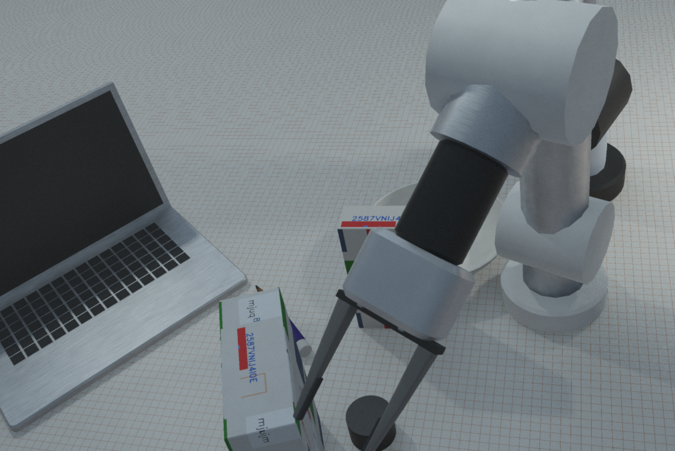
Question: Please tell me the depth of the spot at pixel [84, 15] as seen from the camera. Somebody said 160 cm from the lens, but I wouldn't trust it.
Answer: 181 cm

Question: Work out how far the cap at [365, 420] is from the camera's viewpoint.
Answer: 81 cm

